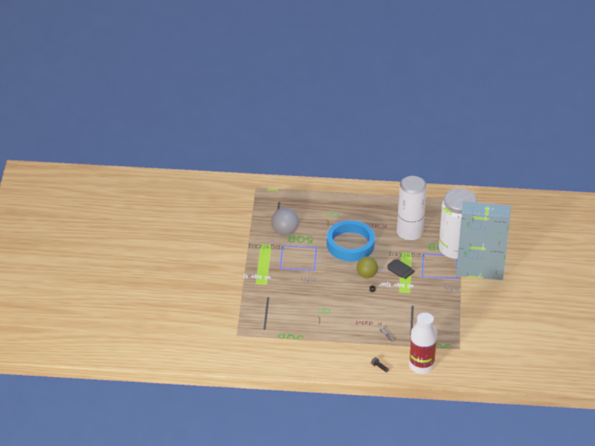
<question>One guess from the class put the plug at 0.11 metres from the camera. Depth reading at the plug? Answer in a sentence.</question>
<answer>Seen from the camera, the plug lies at a depth of 4.12 metres.</answer>
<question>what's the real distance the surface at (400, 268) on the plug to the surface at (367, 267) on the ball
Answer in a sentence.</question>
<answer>The straight-line distance between the surface at (400, 268) on the plug and the surface at (367, 267) on the ball is 0.08 metres.</answer>
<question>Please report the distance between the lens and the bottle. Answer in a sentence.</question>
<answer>The range from the camera to the bottle is 3.87 metres.</answer>
